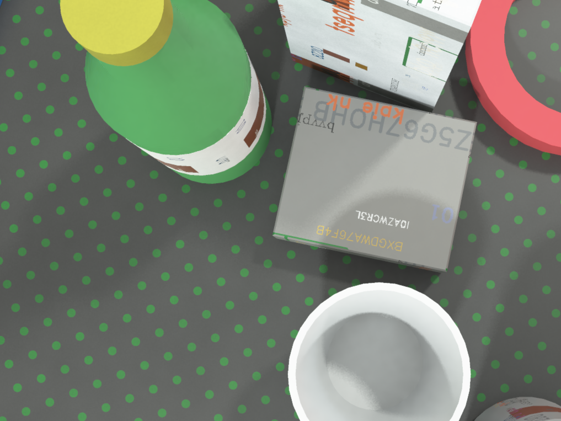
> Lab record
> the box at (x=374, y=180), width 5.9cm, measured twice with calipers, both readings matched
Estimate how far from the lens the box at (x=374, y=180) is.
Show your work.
Physical span ~ 5.9 cm (given)
Opposite edges: (288, 162), (461, 197)
Span in the image = sqrt((461 - 288)**2 + (197 - 162)**2) = 177 px
Focal length ~ 1110 px
Distance from the camera = focal length * physical span / span in the image = 1110 * 5.9 / 177 = 37.0 cm
